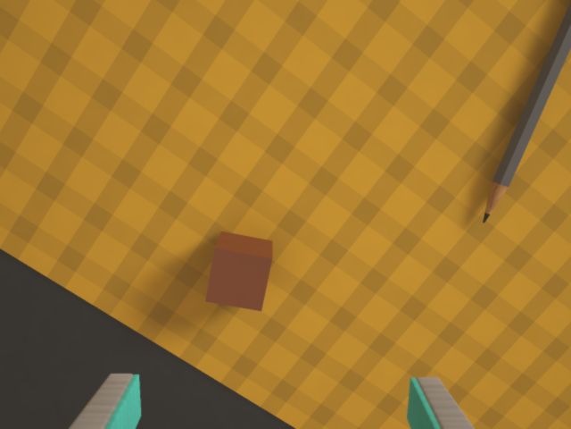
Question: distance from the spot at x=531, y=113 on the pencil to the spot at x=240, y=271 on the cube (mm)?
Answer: 154

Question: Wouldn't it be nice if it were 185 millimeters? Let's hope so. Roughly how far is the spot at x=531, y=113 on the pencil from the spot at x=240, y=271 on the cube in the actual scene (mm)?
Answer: 154

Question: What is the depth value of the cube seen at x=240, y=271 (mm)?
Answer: 222

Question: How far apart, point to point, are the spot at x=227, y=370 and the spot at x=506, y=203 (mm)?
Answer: 172

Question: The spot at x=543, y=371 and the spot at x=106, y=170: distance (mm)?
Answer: 259

